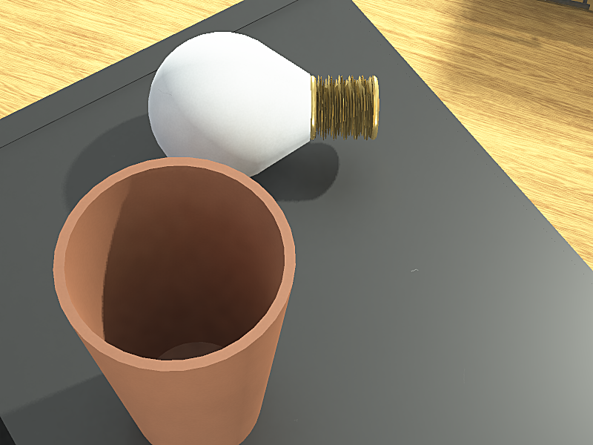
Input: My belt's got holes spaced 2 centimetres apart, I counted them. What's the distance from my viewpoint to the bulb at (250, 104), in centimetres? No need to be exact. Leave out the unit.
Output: 39
